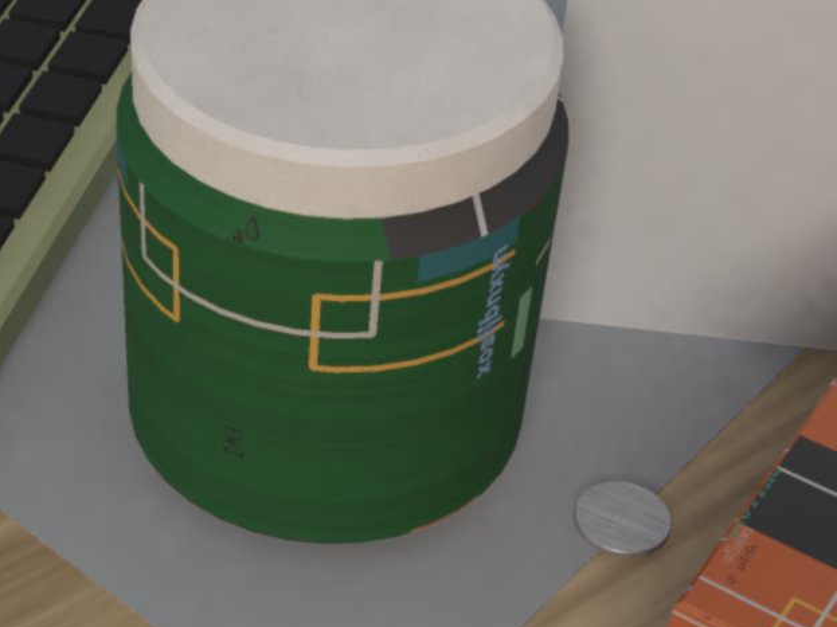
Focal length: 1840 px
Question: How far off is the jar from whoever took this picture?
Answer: The depth of the jar is 0.317 m.

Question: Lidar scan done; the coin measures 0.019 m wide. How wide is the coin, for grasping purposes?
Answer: For the coin, the width is 0.019 m.

